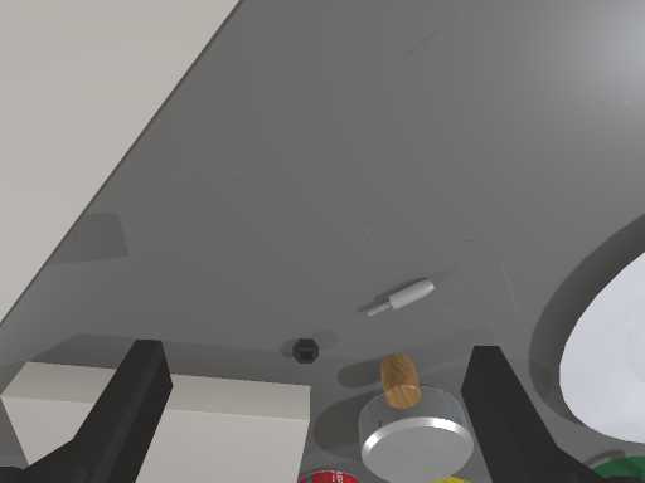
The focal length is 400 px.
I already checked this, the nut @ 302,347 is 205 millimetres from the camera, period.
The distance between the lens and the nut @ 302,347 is 205 millimetres.
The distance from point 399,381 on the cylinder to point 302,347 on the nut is 51 millimetres.
